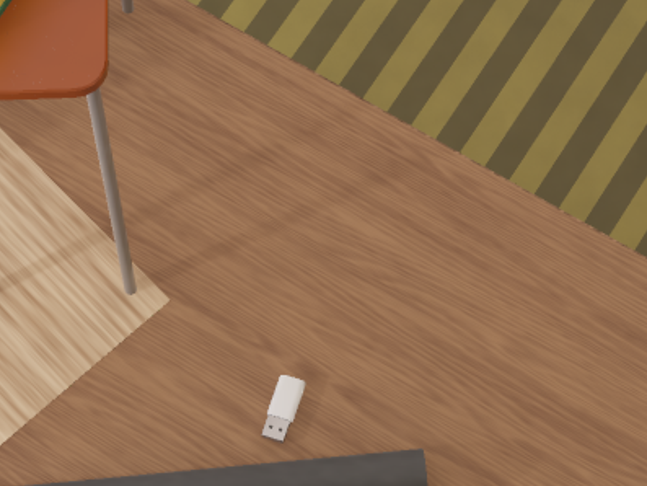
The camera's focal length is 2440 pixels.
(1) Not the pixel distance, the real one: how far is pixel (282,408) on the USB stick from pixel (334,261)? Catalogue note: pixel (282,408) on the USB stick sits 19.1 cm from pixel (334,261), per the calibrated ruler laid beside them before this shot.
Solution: 19.1 cm
